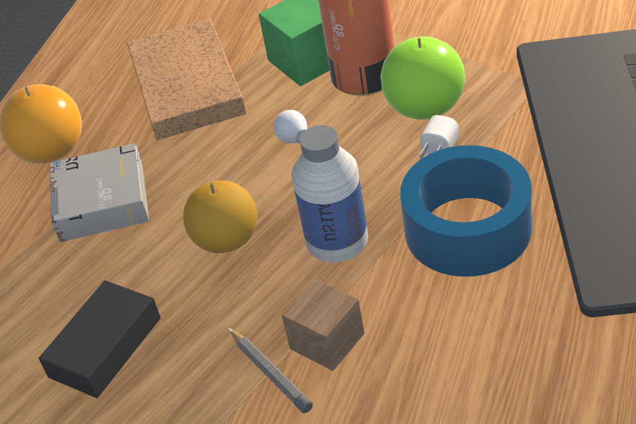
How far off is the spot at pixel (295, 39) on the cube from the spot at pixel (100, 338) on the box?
~364 millimetres.
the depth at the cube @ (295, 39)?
~1095 millimetres.
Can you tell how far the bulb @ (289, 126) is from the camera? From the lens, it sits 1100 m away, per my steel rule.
Roughly 1052 millimetres. The 1100 m figure must have the wrong number or unit.
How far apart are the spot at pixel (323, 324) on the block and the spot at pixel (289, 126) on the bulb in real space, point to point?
~256 millimetres.
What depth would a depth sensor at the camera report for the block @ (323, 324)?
~858 millimetres.
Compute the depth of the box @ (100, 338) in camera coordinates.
~898 millimetres.
